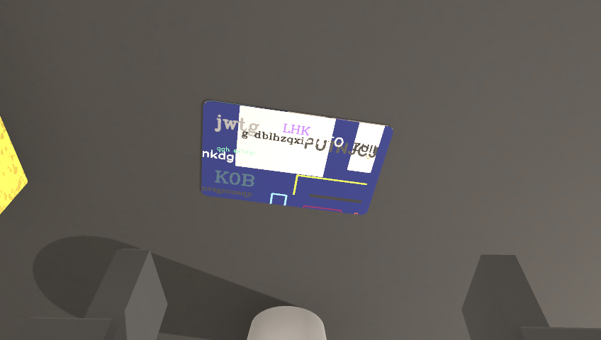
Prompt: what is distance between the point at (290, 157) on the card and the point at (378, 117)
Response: The distance is about 0.04 metres.

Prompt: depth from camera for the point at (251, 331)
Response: I'd estimate 0.27 metres.

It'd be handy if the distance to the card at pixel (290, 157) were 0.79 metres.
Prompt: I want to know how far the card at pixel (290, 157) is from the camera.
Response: About 0.21 metres.

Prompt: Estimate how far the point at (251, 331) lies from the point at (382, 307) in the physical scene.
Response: 0.08 metres

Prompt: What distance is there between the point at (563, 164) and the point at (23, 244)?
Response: My estimate is 0.29 metres.

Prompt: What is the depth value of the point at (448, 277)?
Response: About 0.25 metres from the camera.

